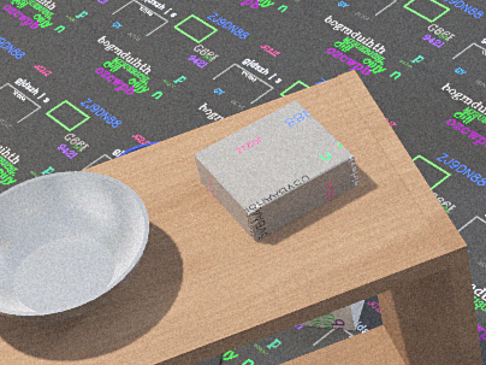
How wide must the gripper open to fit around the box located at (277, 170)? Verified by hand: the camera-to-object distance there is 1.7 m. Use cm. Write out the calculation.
Distance from the camera ≈ 170.0 cm (your figure)
Edges: (219, 201), (334, 137)
Apparent size = √((334 − 219)² + (201 − 137)²) = 132 px
Focal length ≈ 1830 px
Physical size = distance from the camera × apparent size / focal length = 170.0 × 132 / 1830 = 12.3 cm
